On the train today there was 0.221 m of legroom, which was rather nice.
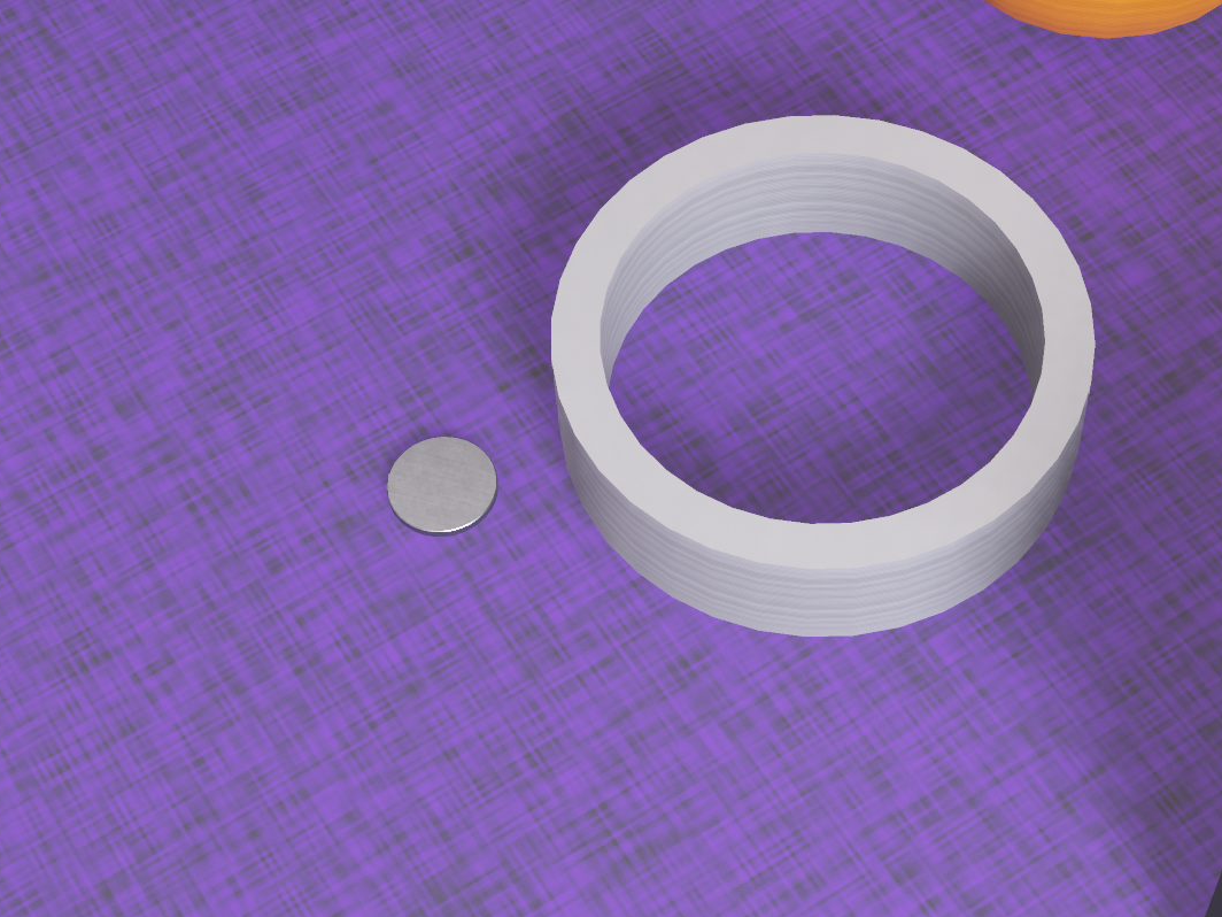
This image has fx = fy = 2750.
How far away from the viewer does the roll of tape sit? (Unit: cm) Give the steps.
Real size ≈ 9.1 cm
Endpoints: (554, 375), (1091, 375)
Apparent size = 1091 - 554 = 537 px
Distance from the camera = focal length * real size / apparent size = 2750 * 9.1 / 537 = 46.6 cm
